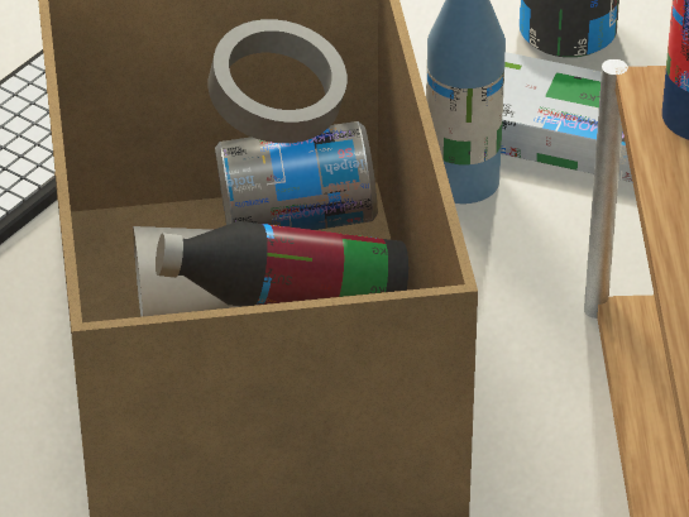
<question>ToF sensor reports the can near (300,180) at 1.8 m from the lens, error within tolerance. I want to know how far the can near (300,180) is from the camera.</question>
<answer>That's given as 1.8 m.</answer>
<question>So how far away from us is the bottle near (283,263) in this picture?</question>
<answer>It's 1.75 m away.</answer>
